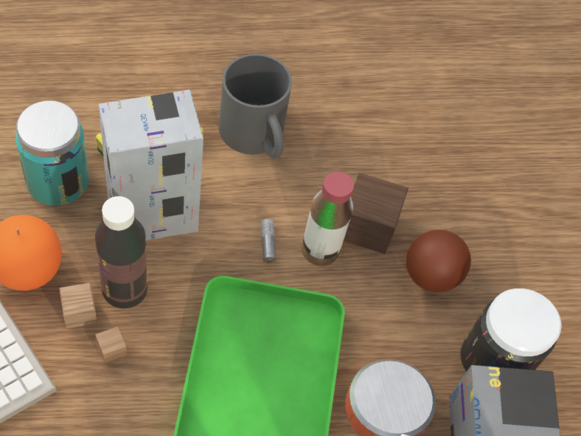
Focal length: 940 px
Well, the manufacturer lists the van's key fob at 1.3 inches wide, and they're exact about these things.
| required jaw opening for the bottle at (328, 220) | 1.6 inches |
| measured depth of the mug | 44 inches |
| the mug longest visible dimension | 4.4 inches |
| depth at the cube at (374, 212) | 39.5 inches |
